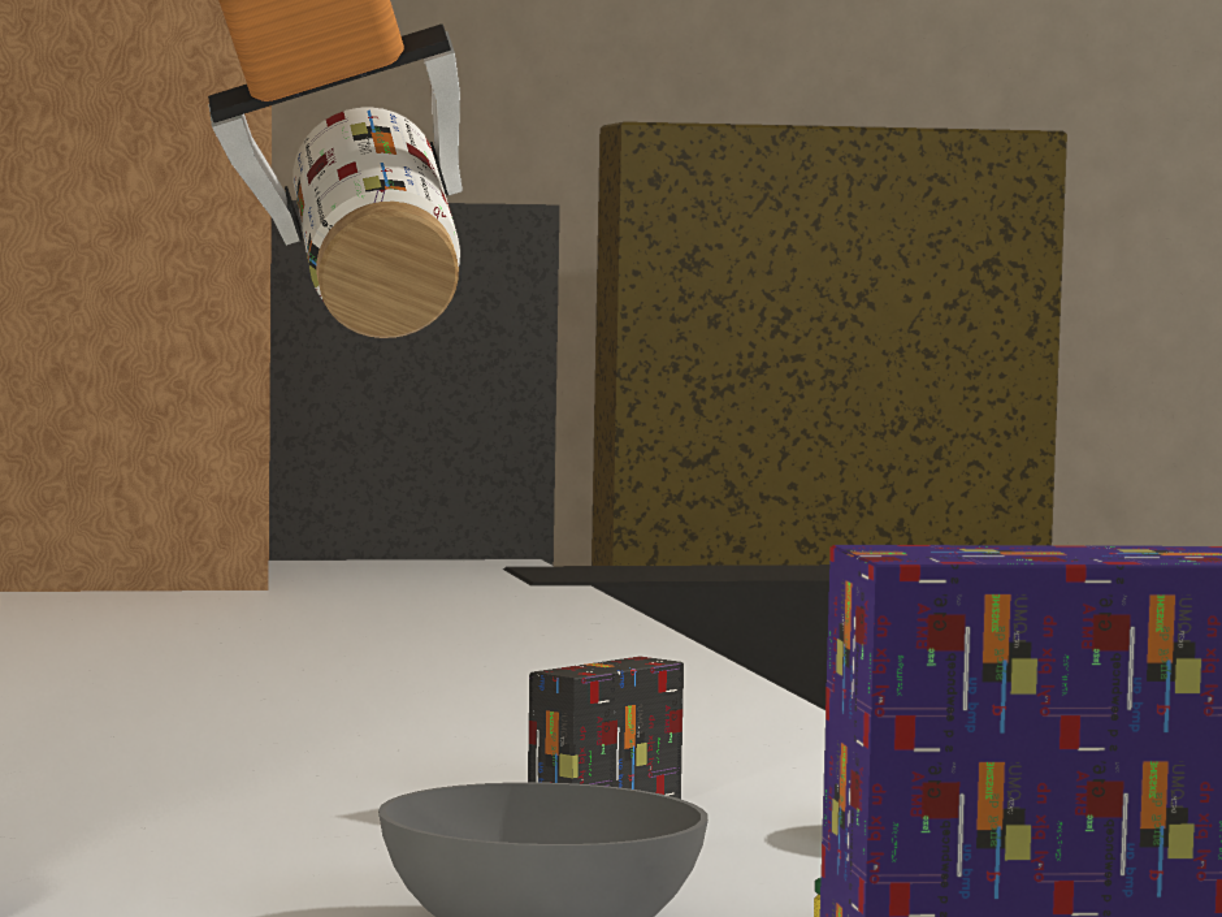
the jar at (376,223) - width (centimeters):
7.2
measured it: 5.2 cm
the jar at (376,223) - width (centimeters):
5.2
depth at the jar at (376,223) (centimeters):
101.9
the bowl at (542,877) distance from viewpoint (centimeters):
83.3
